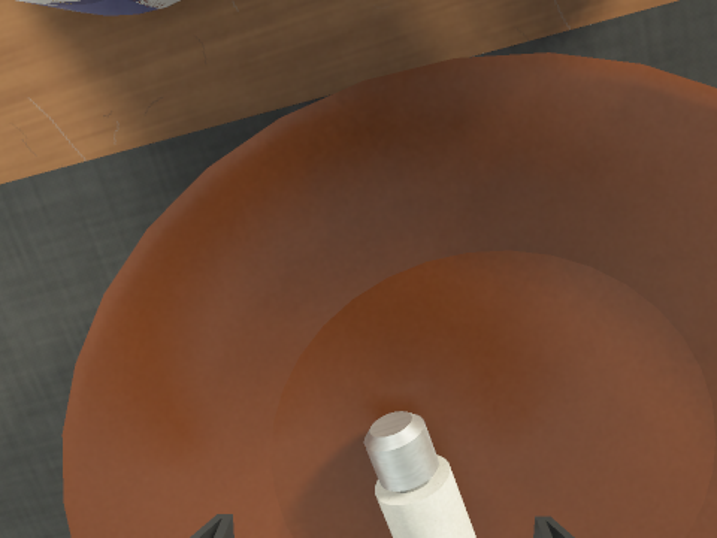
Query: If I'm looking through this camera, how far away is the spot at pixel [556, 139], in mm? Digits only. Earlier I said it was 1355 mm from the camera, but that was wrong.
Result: 121
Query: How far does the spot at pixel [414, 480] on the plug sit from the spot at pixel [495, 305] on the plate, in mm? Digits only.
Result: 40
